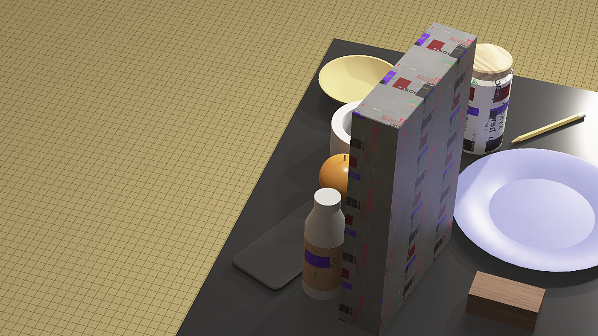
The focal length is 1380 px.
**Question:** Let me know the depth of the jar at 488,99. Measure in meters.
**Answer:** 1.76

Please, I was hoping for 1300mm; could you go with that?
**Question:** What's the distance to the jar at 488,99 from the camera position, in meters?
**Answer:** 1.76

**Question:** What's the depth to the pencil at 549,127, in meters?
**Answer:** 1.86

